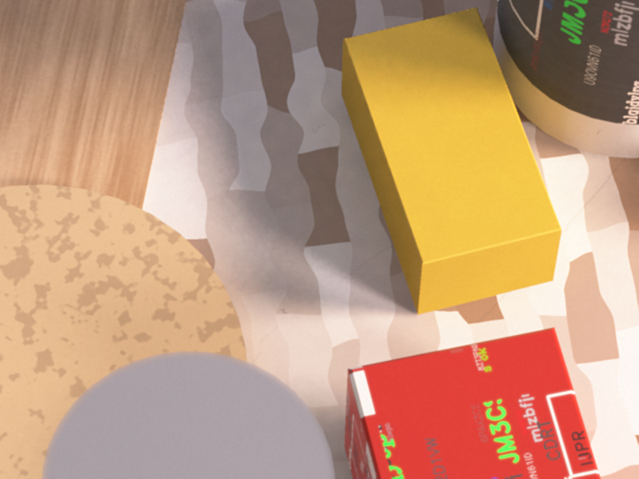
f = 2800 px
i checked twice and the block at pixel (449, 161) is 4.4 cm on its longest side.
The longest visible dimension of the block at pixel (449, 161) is 4.4 cm.
